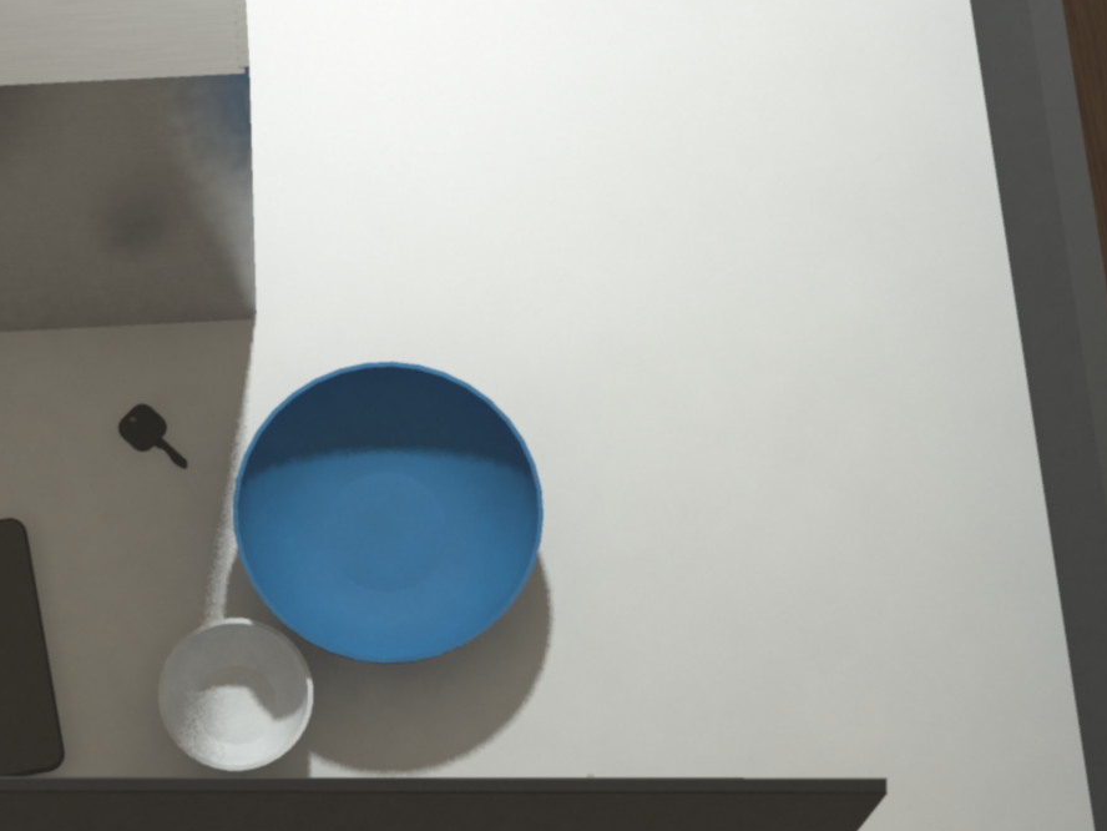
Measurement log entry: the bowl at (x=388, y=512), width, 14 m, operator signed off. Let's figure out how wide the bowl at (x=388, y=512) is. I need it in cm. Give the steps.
14 m can't be right, so I'll go by the picture.
Distance from the camera ≈ 243.5 cm
Edge pixels: (233, 512), (542, 512)
Span in the image = 542 - 233 = 309 px
Focal length ≈ 4000 px
Real span = distance from the camera × span in the image / focal length = 243.5 × 309 / 4000 = 18.8 cm
